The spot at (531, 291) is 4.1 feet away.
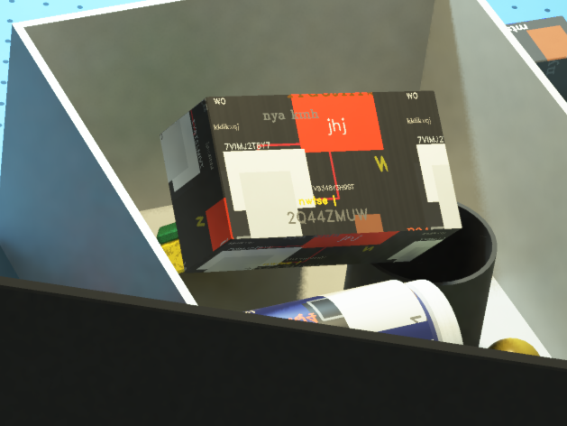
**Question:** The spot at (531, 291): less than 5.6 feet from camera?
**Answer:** Yes

